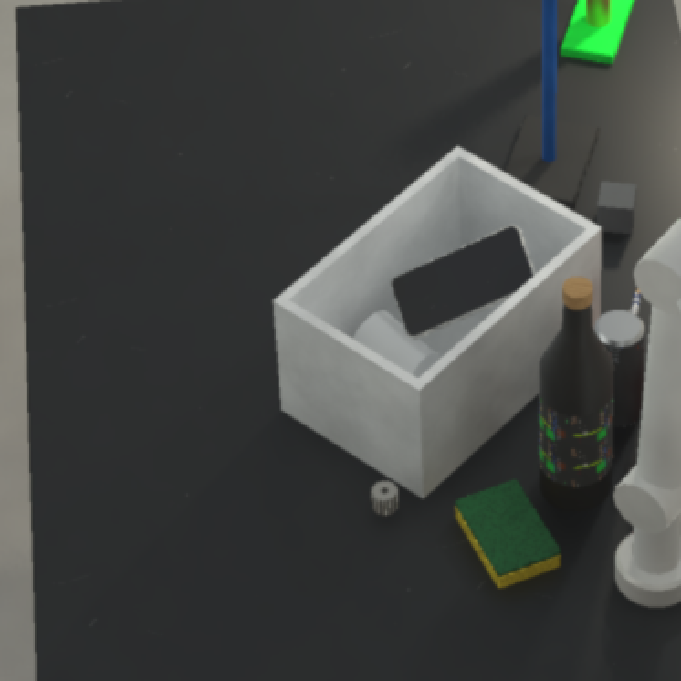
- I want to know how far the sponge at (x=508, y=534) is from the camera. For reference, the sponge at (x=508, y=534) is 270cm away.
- That's 270cm.
